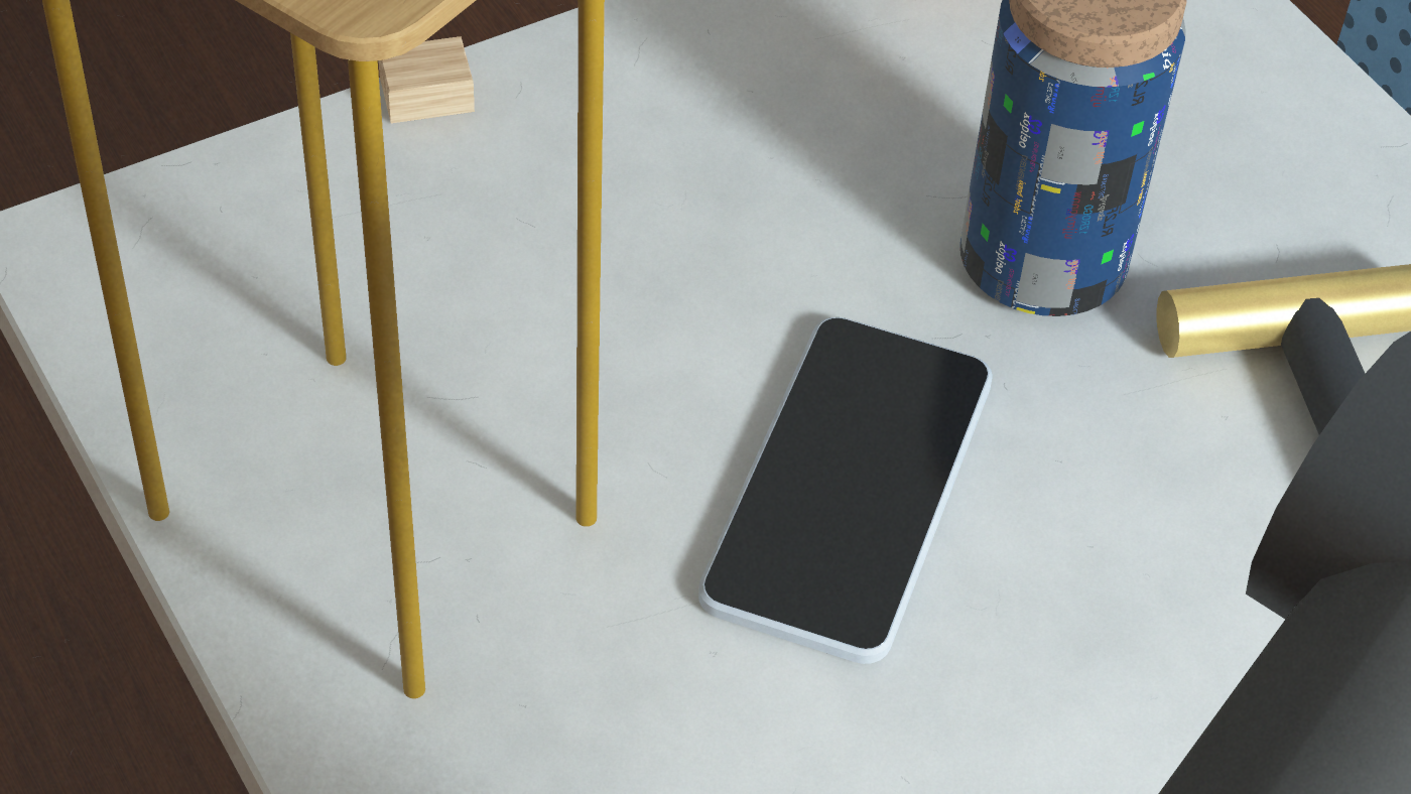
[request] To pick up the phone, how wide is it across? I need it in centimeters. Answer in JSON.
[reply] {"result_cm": 7.3}
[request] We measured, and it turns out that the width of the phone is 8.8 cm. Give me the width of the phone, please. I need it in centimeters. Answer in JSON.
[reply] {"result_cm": 8.8}
